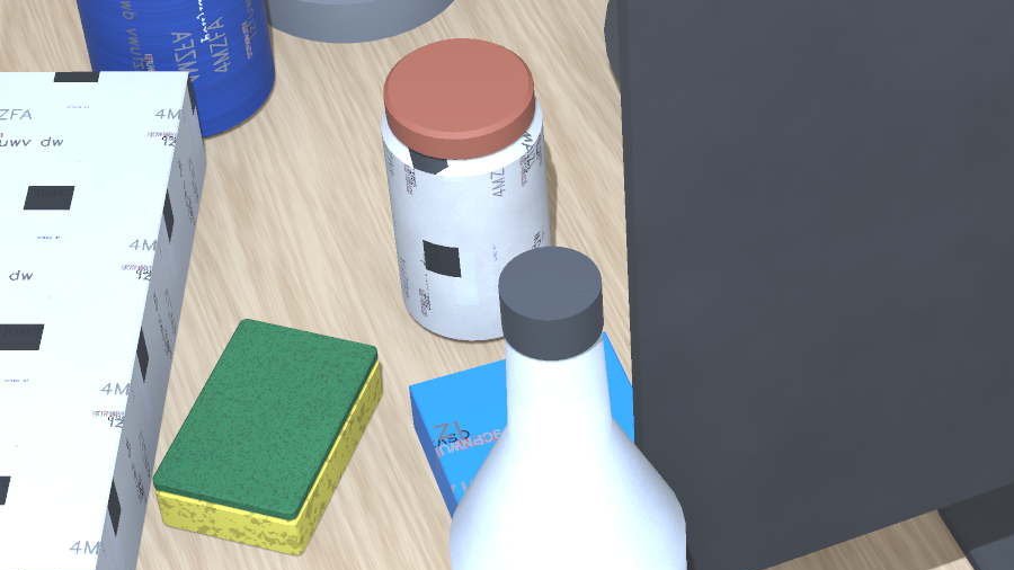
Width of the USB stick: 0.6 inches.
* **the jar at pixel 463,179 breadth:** 2.5 inches
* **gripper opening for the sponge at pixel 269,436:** 2.6 inches
